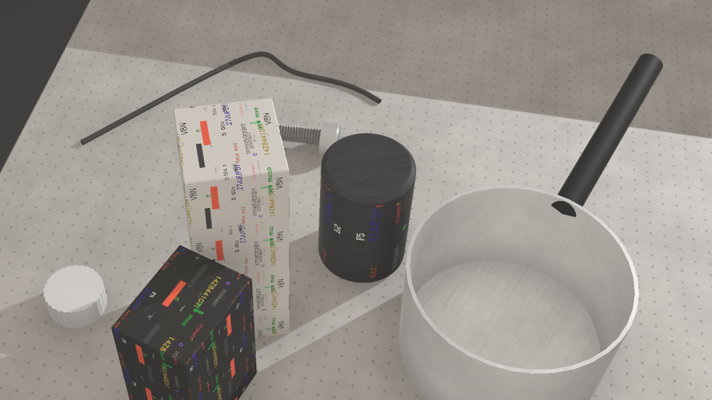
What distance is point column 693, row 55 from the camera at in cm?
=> 103.3 cm
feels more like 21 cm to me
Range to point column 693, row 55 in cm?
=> 103.3 cm
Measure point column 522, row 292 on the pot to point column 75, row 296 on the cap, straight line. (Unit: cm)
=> 36.2 cm
